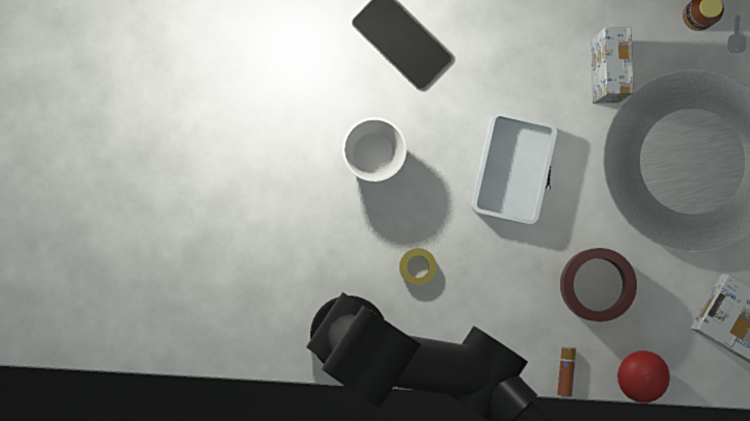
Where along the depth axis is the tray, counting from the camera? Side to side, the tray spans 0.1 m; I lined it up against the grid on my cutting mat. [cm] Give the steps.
Real size = 10.0 cm (given)
Opposite edges: (480, 161), (547, 175)
Size in pixels = √((547 − 480)² + (175 − 161)²) = 68 px
Focal length ≈ 2190 px
Distance from the camera = focal length × real size ÷ size in pixels = 2190 × 10.0 ÷ 68 = 322.1 cm
